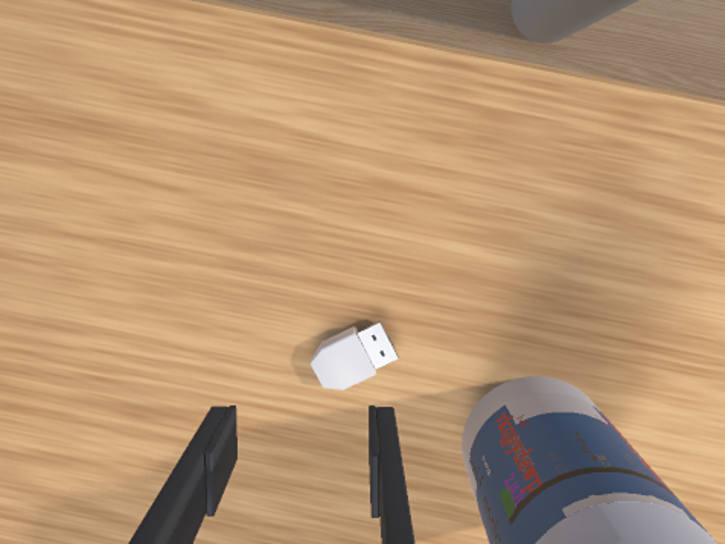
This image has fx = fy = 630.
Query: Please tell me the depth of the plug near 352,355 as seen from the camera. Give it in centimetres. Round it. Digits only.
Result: 21
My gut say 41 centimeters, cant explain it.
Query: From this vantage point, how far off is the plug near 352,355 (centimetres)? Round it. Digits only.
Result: 21
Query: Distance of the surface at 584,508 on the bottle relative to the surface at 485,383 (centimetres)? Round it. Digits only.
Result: 8
